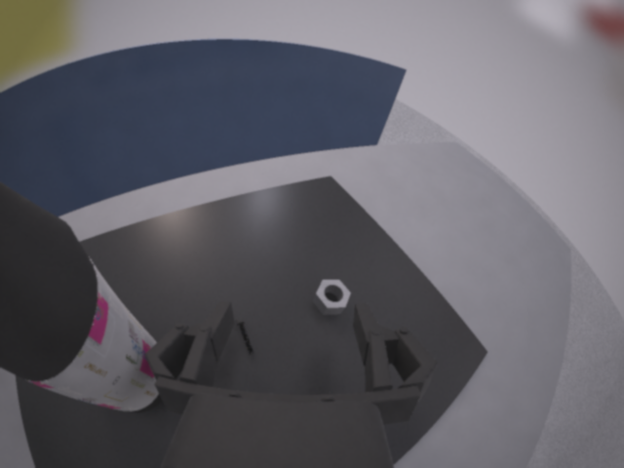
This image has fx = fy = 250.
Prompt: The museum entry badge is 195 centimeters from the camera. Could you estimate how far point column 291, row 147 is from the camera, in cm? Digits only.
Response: 73.6

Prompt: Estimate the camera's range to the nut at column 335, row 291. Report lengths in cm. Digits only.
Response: 20.9

